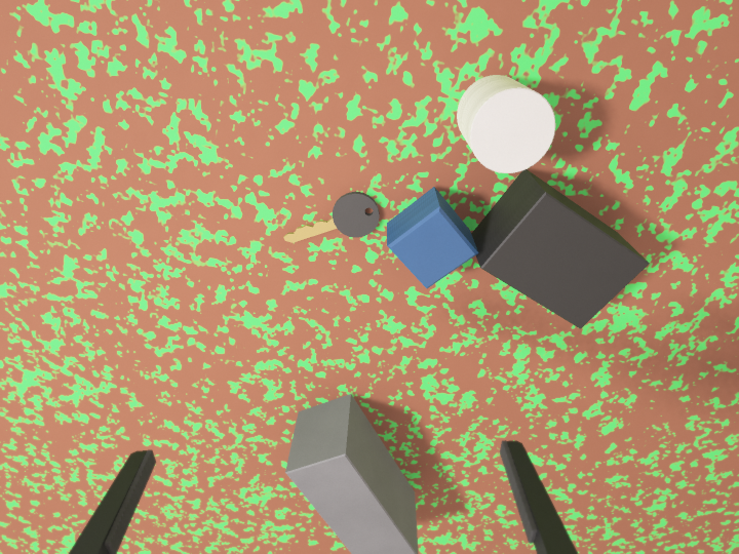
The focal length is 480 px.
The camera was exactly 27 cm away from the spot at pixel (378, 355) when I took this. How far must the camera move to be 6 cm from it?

21 cm

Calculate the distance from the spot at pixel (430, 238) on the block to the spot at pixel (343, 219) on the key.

4.6 cm

